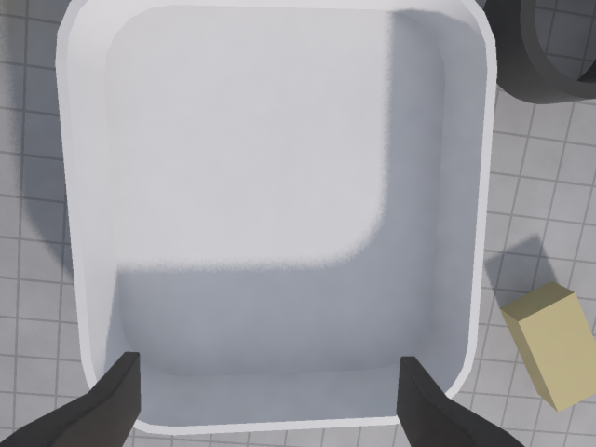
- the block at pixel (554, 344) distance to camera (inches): 13
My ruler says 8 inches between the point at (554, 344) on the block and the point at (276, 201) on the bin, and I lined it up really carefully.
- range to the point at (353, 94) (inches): 11
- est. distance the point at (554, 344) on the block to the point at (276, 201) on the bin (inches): 8
